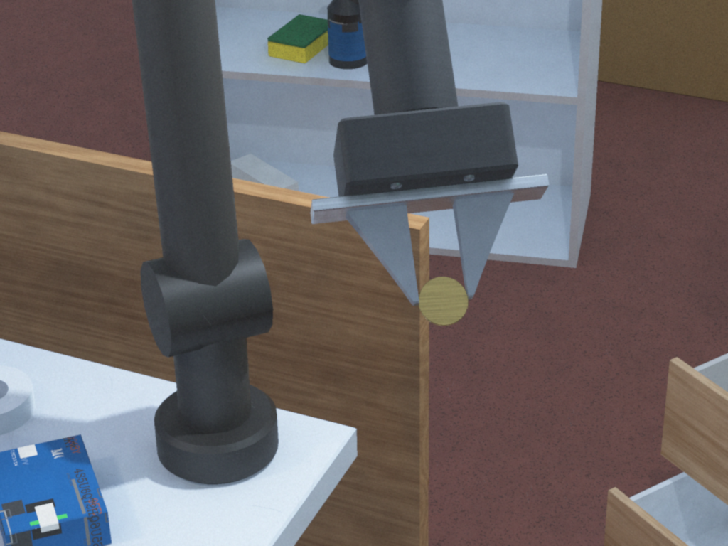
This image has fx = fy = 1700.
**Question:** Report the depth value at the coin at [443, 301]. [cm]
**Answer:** 78.4 cm

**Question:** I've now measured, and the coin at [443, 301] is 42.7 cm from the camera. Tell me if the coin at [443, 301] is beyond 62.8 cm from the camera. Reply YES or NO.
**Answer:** NO

